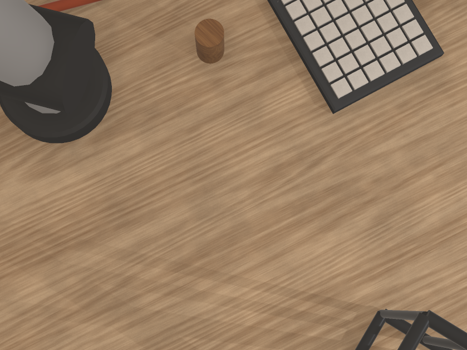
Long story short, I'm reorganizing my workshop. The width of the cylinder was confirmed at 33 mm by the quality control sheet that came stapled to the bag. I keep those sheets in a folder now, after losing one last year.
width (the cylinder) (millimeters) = 33
